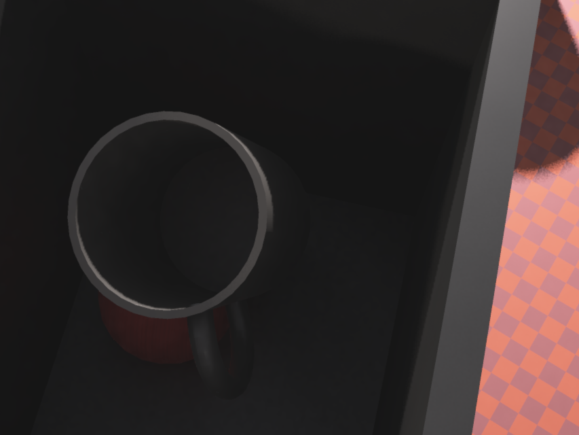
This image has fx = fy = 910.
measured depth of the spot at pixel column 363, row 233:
51.2 cm.
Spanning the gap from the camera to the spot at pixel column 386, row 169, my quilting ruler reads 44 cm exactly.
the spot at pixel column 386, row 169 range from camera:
44 cm.
